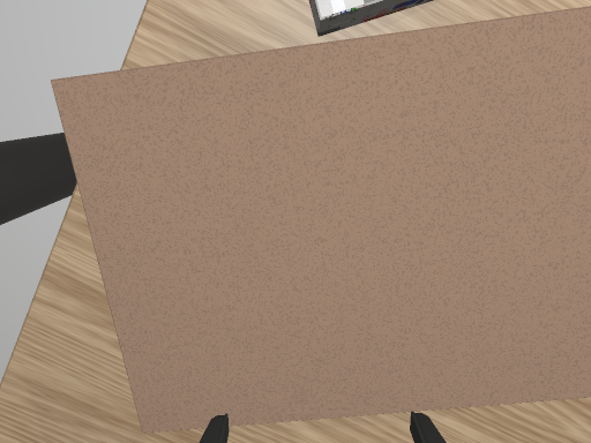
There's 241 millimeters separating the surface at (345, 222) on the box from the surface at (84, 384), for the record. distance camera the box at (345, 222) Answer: 211 millimeters
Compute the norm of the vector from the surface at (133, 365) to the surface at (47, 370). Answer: 129 millimeters
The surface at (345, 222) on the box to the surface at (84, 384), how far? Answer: 241 millimeters
